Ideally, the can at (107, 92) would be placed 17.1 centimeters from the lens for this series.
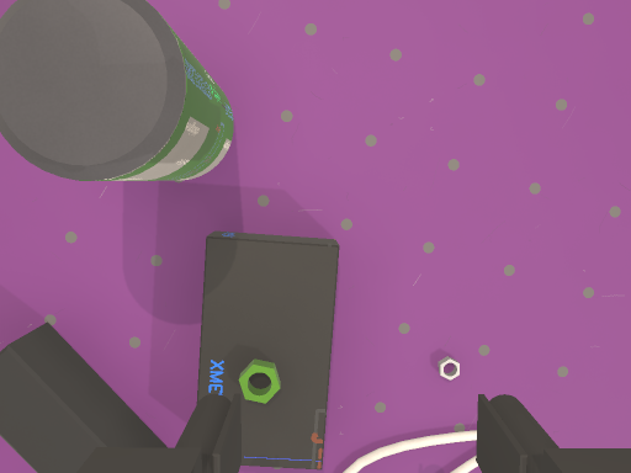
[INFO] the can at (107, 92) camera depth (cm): 15.5
